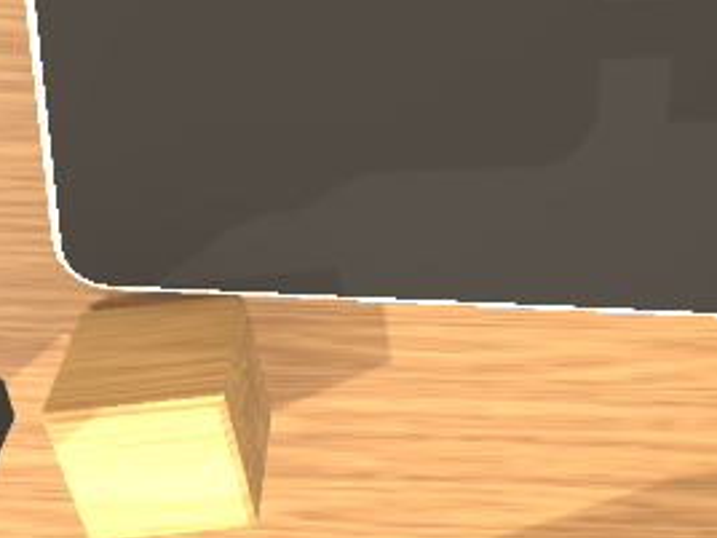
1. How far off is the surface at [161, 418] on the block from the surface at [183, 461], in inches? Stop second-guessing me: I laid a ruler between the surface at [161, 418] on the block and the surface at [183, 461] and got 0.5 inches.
The surface at [161, 418] on the block and the surface at [183, 461] are 0.5 inches apart.
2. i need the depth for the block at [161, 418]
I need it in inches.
In camera coordinates, the block at [161, 418] has a depth of 8.7 inches.
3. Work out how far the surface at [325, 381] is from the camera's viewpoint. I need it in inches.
The surface at [325, 381] is at a depth of 10.5 inches.
